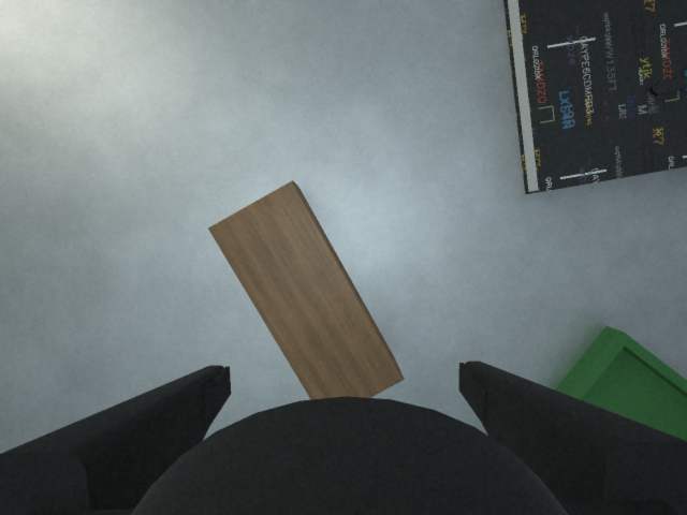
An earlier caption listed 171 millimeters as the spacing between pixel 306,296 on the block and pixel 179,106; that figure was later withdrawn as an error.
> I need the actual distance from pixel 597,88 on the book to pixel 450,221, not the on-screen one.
From pixel 597,88 on the book to pixel 450,221 it is 118 millimeters.
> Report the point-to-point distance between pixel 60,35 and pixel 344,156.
In the real scene, pixel 60,35 and pixel 344,156 are separated by 192 millimeters, point to point.
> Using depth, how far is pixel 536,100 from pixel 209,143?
The segment joining pixel 536,100 and pixel 209,143 has a length of 208 millimeters.
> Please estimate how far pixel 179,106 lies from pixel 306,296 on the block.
From pixel 306,296 on the block to pixel 179,106 it is 148 millimeters.
